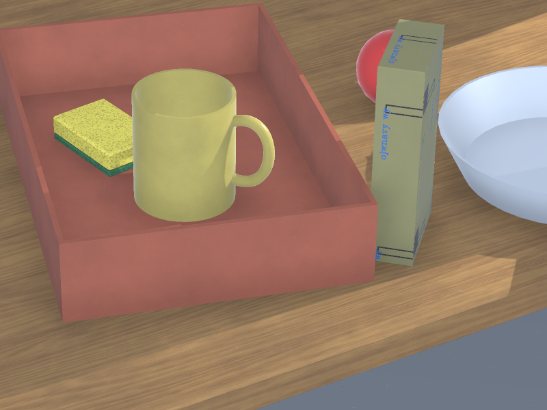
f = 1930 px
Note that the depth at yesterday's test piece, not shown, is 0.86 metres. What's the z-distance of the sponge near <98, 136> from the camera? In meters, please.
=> ~1.74 metres
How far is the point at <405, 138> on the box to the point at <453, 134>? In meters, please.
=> ~0.21 metres
